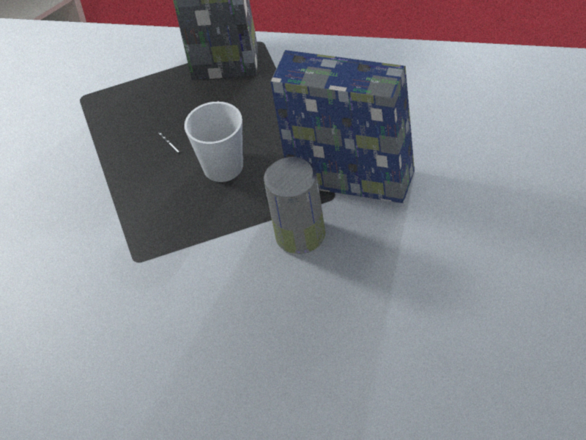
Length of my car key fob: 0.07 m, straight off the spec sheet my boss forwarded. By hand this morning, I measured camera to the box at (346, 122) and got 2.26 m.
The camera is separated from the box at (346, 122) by 2.26 m.
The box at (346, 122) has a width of 0.2 m.
